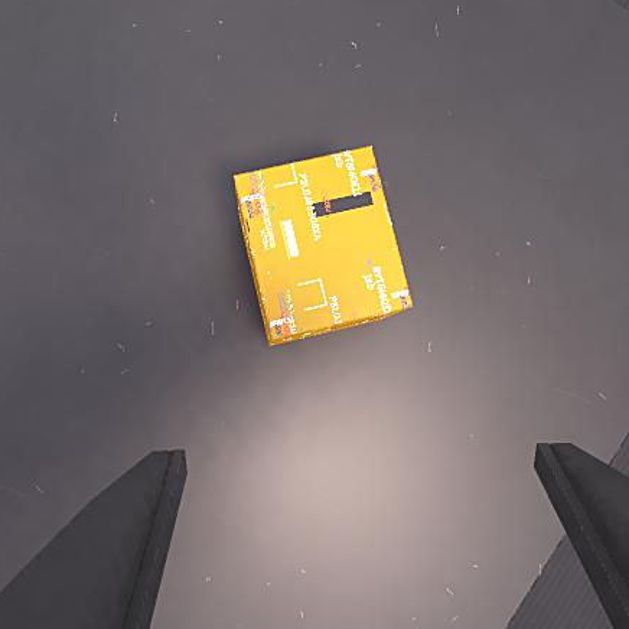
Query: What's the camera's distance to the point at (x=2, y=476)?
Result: That's 36.7 centimetres.
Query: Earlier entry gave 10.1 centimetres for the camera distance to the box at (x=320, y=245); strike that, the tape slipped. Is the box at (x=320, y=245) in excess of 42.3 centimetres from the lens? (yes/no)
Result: no
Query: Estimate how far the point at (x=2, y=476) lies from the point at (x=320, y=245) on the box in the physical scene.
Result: About 22.4 centimetres.
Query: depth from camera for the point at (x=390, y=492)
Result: 38.4 centimetres.
